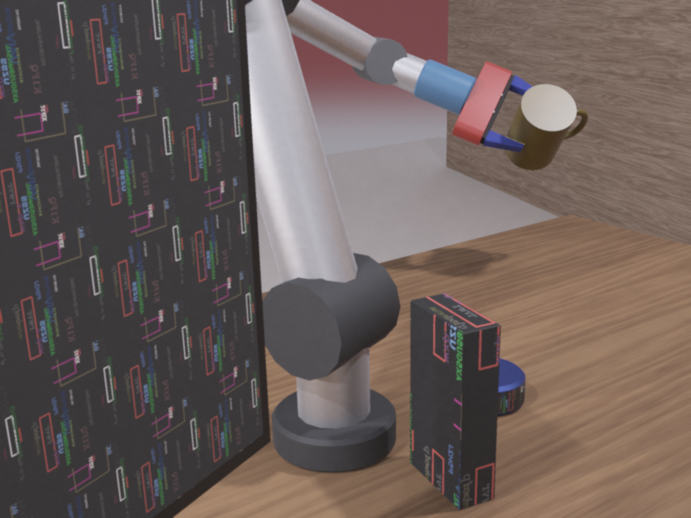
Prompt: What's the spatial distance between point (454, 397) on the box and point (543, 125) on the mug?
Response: ~0.592 m

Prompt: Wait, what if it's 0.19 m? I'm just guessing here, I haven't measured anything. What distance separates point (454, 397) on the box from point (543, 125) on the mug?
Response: ~0.592 m

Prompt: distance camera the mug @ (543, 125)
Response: ~1.184 m

